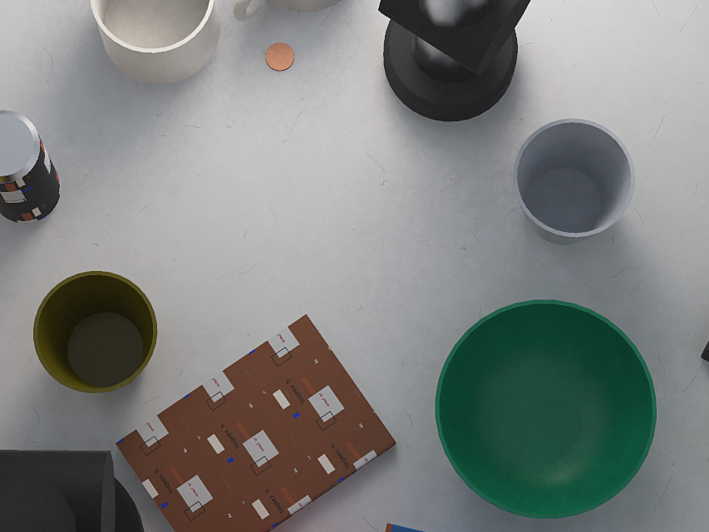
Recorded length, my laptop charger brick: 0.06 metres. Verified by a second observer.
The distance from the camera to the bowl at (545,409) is 1.8 metres.
